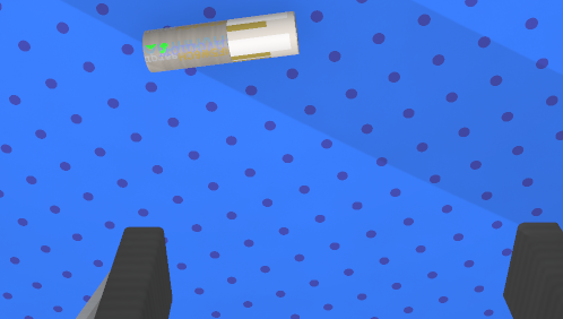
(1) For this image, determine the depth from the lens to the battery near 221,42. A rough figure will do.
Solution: 25 centimetres
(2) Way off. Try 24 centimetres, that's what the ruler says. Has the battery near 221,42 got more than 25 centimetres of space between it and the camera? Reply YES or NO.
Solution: NO
